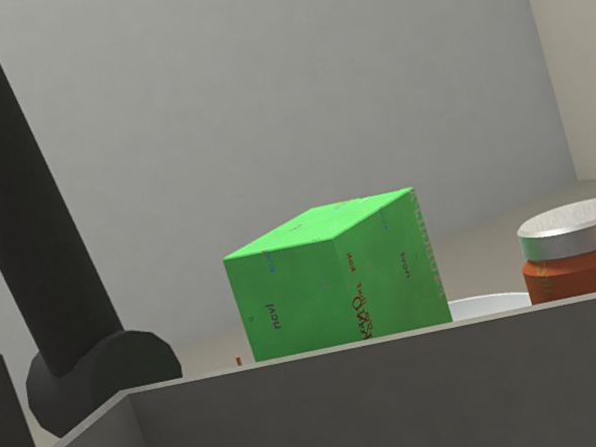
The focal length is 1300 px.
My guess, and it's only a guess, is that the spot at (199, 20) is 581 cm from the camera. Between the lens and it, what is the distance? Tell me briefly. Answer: Depth: 423 cm.
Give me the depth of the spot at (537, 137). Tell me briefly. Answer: The depth is 485 cm.
